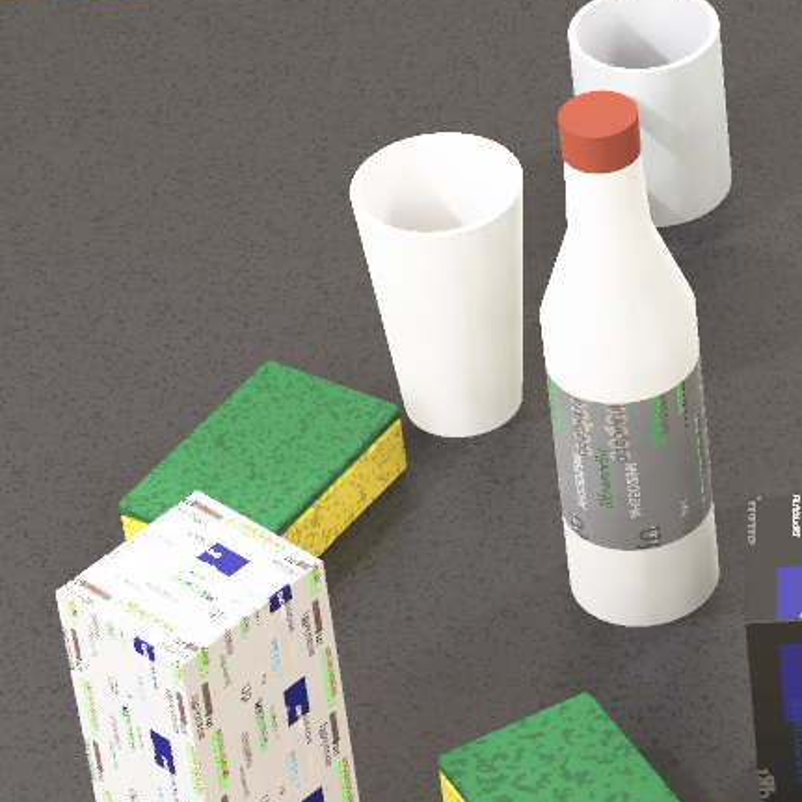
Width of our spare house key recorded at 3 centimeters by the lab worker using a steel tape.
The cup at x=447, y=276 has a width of 6 centimeters.
